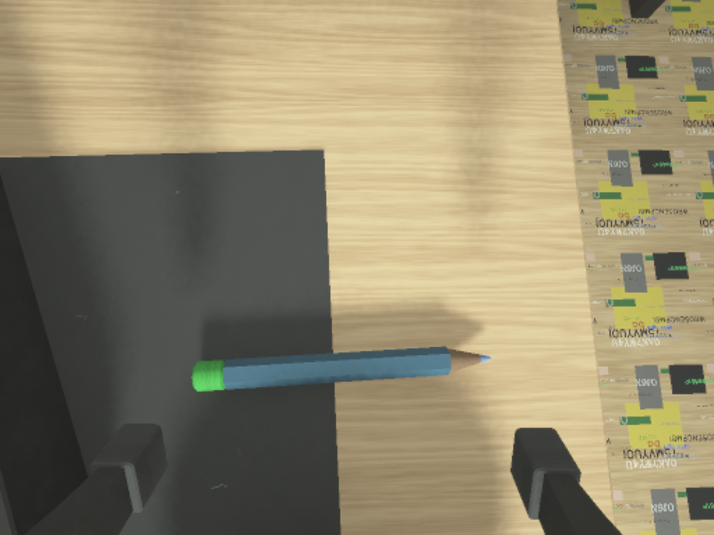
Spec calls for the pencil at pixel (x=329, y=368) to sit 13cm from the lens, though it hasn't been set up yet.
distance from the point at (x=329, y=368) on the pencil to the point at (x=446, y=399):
4.7cm.
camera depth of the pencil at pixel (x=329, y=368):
15.8cm.
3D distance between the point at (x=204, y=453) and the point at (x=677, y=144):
145.8cm.
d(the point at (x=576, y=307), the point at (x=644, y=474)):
115.3cm.
